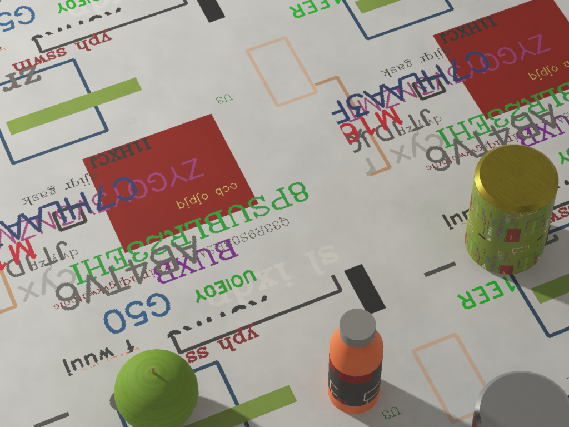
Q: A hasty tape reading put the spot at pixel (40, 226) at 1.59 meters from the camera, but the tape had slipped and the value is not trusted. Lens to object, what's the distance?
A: ~1.53 meters
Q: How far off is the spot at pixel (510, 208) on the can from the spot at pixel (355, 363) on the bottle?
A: ~0.2 meters
